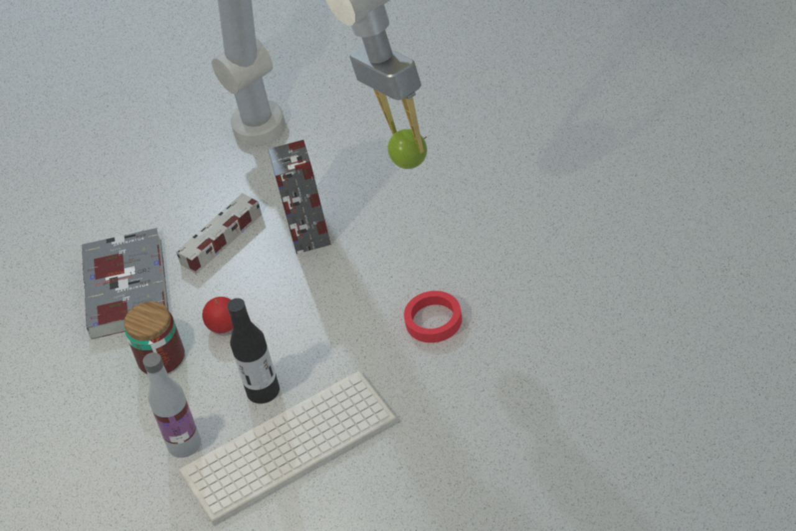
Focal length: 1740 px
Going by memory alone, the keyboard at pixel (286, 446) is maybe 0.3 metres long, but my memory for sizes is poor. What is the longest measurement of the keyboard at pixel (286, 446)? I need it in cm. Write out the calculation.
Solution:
Depth ≈ 295.1 cm
Opposite edges: (195, 497), (378, 394)
Apparent span = √((378 - 195)² + (497 - 394)²) = 210 px
Actual span = depth · apparent span / focal length = 295.1 · 210 / 1740 = 35.6 cm
